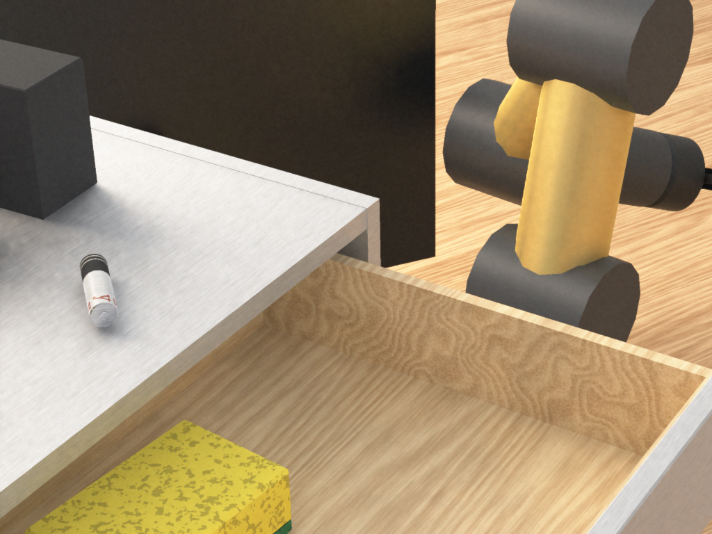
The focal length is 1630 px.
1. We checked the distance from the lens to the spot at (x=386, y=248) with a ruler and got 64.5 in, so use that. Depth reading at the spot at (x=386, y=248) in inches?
64.5
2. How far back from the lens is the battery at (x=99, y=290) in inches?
33
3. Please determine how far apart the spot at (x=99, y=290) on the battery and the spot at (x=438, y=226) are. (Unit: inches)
43.4
